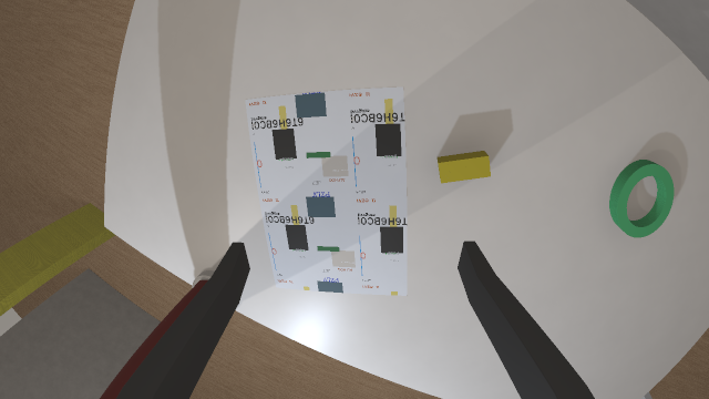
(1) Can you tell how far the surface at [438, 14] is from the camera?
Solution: approx. 13.7 inches
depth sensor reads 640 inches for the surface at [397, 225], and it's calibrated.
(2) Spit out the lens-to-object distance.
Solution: That 640 inches doesn't fit this picture. I'd estimate 17.7 inches.
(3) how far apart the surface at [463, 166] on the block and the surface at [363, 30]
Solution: approx. 7.9 inches
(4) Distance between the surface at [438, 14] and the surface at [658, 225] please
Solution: approx. 16.8 inches
